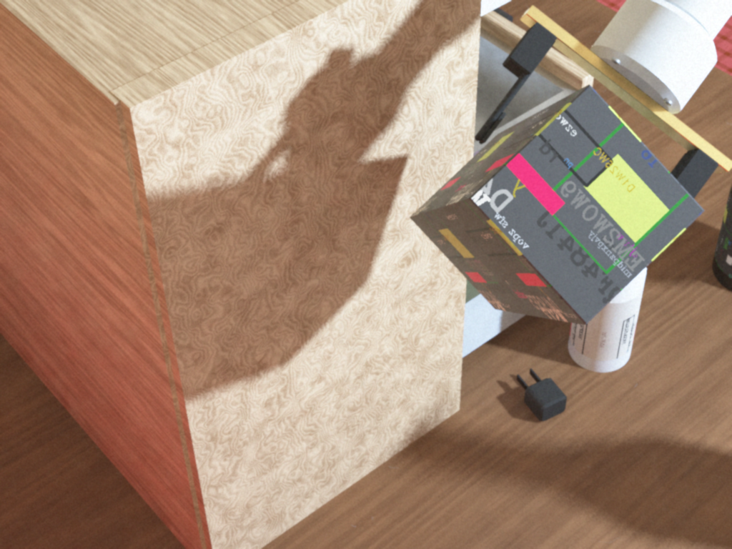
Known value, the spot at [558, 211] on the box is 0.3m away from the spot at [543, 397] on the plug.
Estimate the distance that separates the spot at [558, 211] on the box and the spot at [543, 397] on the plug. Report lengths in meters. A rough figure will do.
0.3m.

